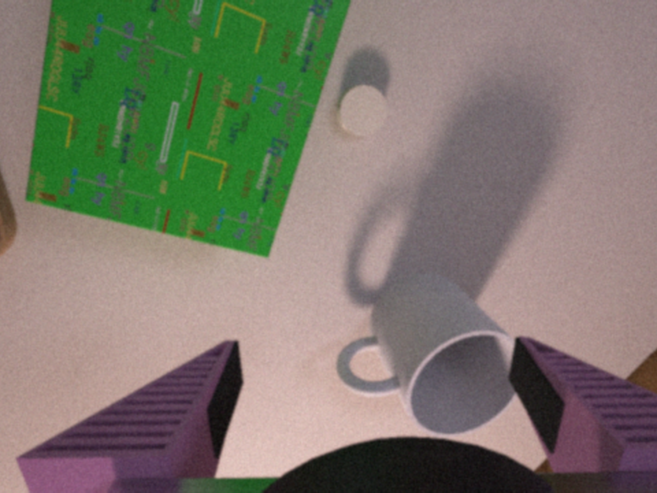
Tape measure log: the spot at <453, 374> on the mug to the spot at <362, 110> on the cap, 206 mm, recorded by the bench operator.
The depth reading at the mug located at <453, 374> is 312 mm.
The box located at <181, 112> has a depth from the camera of 162 mm.
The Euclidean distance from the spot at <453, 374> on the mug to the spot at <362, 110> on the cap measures 206 mm.
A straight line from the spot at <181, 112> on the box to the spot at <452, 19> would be 177 mm long.
